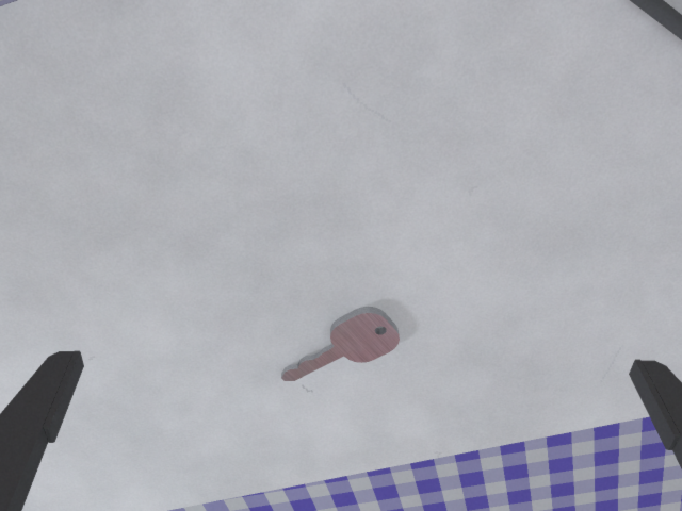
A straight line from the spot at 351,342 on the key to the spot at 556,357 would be 7.6cm long.
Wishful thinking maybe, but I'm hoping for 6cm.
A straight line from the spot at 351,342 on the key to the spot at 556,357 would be 7.6cm long.
